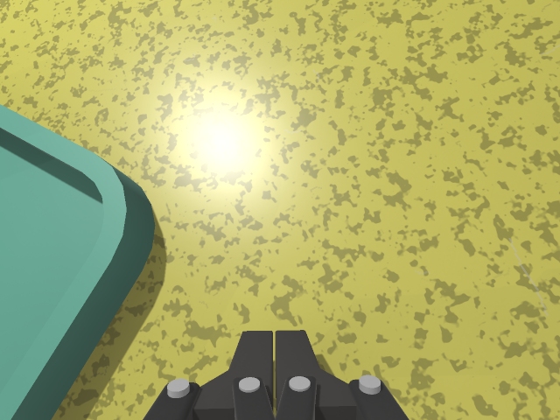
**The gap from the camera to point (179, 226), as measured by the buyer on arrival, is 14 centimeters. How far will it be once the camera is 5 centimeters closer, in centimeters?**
9 centimeters

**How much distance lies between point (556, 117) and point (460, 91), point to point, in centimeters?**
3.2 centimeters

